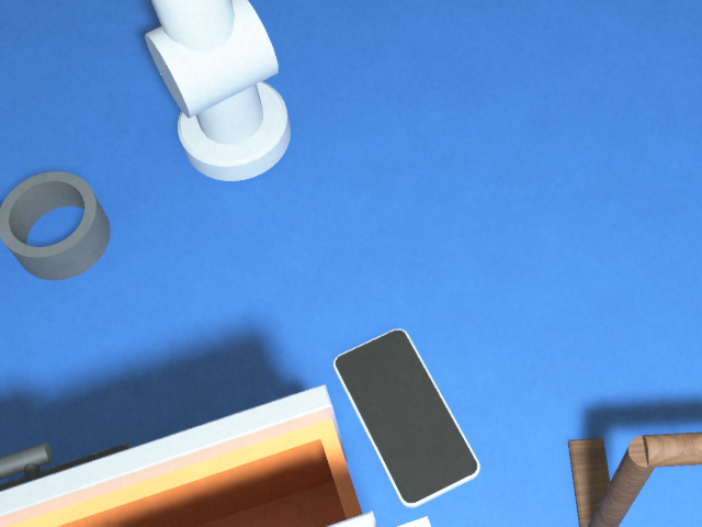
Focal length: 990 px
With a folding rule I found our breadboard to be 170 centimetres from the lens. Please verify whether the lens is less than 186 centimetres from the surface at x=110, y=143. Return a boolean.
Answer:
True
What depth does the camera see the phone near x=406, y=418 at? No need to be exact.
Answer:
89 centimetres
